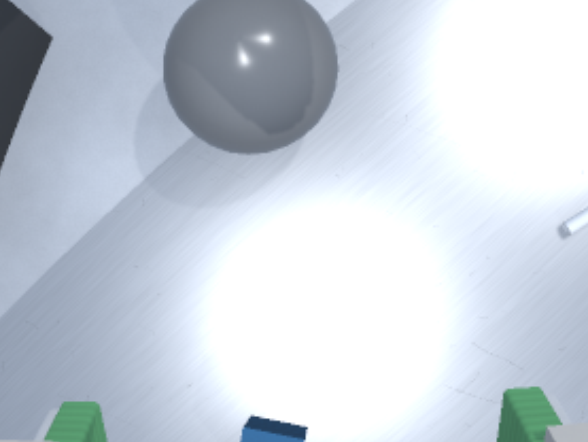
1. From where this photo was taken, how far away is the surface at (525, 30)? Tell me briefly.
Around 0.272 metres.
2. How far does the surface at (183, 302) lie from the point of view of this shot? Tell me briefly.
The depth is 0.27 metres.
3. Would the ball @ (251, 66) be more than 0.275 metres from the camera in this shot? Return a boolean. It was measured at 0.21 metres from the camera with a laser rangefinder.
false
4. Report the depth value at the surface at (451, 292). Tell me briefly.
The camera is 0.259 metres from the surface at (451, 292).
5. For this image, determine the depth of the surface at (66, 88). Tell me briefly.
Depth: 0.279 metres.
